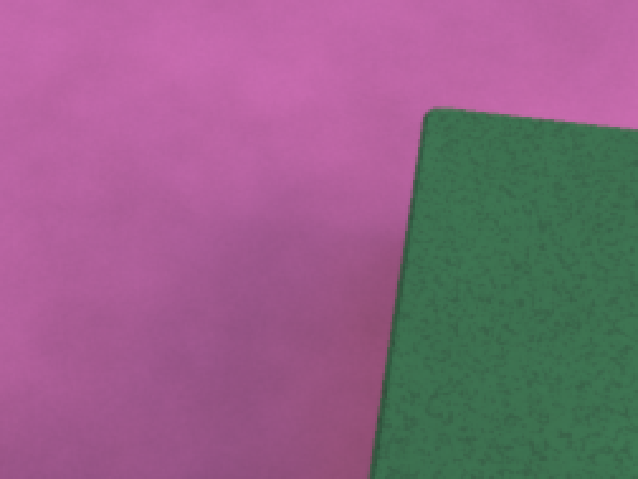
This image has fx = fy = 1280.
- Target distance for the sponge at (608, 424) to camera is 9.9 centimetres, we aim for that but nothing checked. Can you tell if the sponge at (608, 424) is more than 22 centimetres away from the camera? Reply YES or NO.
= NO
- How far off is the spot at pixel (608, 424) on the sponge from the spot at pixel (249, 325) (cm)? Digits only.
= 7.9
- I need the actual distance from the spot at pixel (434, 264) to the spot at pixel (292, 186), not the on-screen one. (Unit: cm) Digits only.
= 6.6
